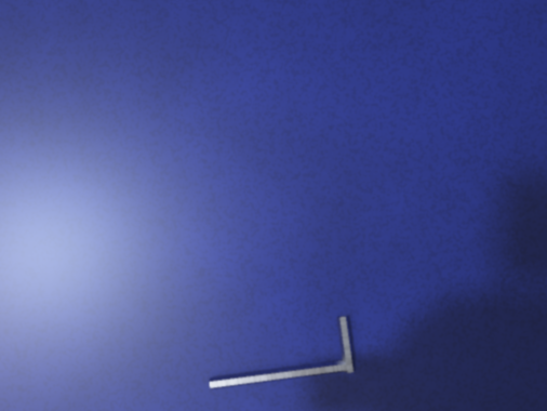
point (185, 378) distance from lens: 214 mm
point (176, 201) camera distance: 219 mm
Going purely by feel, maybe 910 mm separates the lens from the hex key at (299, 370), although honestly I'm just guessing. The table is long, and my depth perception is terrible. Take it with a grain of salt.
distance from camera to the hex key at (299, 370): 210 mm
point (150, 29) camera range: 223 mm
